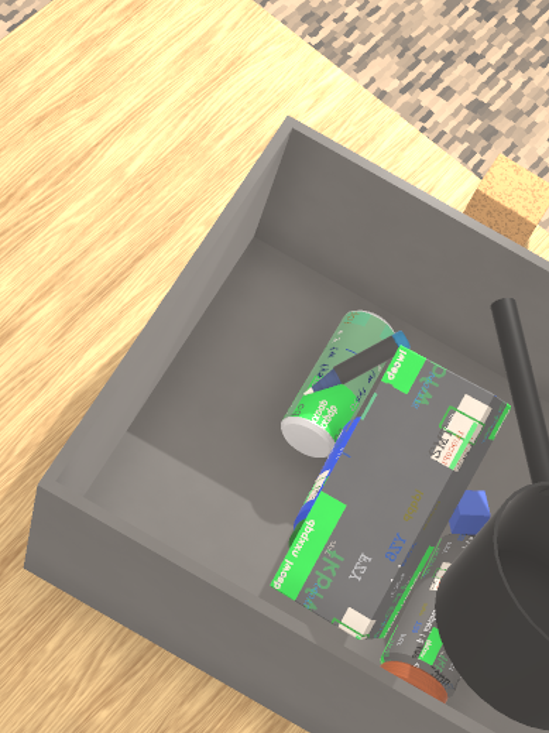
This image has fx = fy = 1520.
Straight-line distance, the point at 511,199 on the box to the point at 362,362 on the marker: 24 cm.
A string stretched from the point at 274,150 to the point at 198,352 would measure 19.9 cm.
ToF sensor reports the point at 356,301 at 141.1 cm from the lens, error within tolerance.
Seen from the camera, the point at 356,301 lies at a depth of 141.1 cm.
